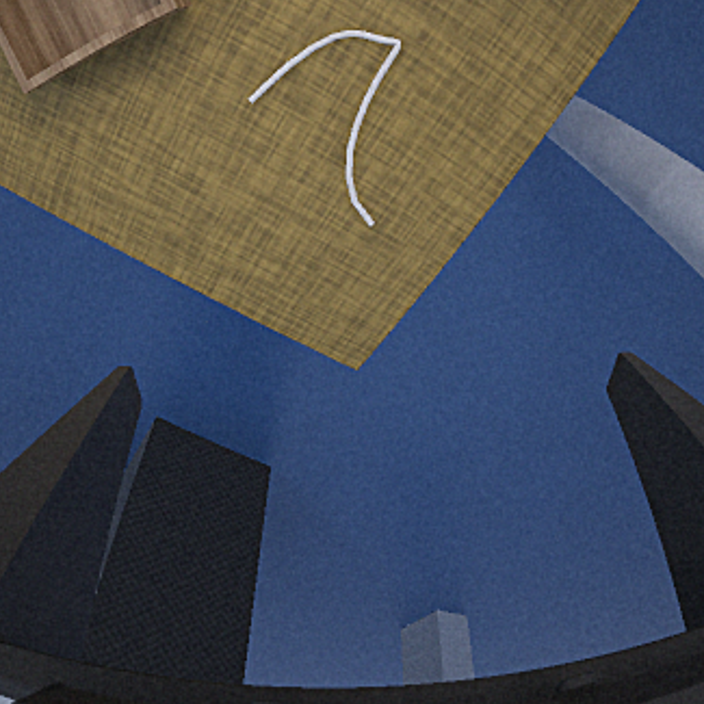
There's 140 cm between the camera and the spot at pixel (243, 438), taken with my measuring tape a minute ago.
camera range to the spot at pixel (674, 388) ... 9.5 cm
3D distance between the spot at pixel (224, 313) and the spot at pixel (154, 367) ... 25.3 cm
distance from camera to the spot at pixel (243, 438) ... 140 cm
